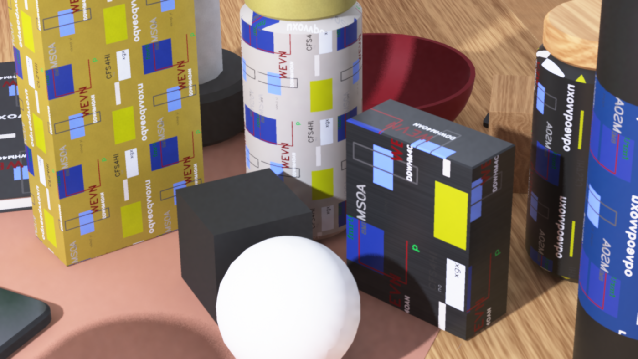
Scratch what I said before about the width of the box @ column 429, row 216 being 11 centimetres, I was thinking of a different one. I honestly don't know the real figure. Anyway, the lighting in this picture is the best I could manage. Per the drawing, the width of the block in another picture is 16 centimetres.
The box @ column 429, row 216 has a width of 8 centimetres.
